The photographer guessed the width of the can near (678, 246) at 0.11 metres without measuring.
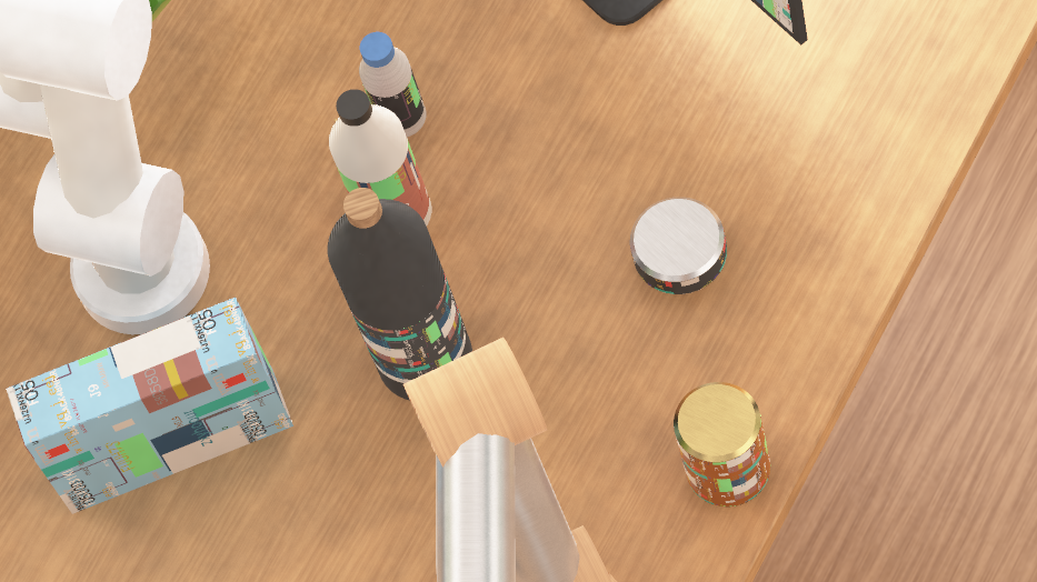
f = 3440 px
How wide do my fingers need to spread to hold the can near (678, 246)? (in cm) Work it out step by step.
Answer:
Distance from the camera ≈ 308.1 cm
Endpoints: (630, 245), (726, 245)
Apparent size = 726 - 630 = 96 px
Actual size = distance from the camera * apparent size / focal length = 308.1 * 96 / 3440 = 8.6 cm
